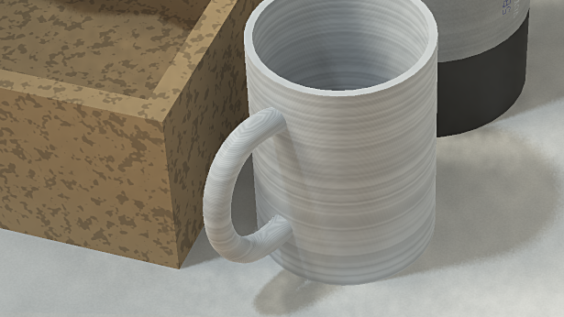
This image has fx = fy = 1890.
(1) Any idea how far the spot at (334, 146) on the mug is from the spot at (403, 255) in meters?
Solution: around 0.068m
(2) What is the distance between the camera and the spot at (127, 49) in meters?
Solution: around 0.823m
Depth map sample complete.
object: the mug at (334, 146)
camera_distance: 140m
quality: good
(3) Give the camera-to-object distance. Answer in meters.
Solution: I think there's been a mix-up: it looks like 0.669m, not 140m.
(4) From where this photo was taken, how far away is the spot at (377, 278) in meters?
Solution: around 0.717m
